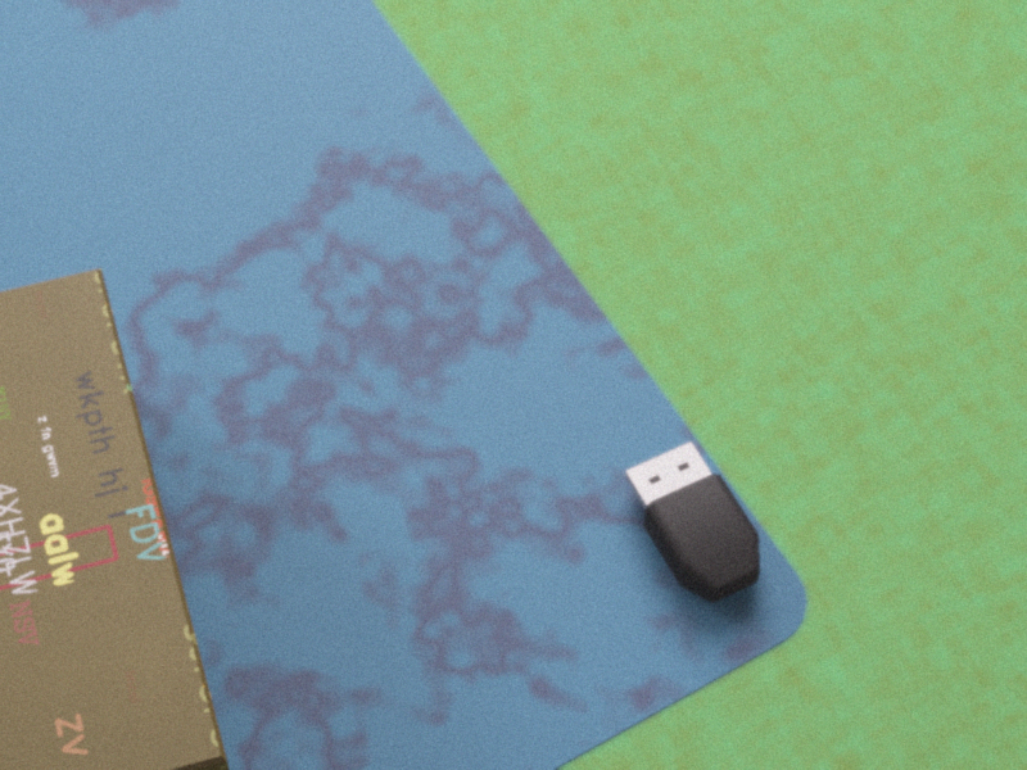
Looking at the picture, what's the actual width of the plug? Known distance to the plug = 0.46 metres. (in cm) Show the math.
Distance ≈ 46.0 cm (your figure)
Edge pixels: (657, 547), (735, 499)
Apparent size = sqrt((735 - 657)^2 + (547 - 499)^2) = 92 px
Focal length ≈ 2470 px
Physical size = distance * apparent size / focal length = 46.0 * 92 / 2470 = 1.7 cm
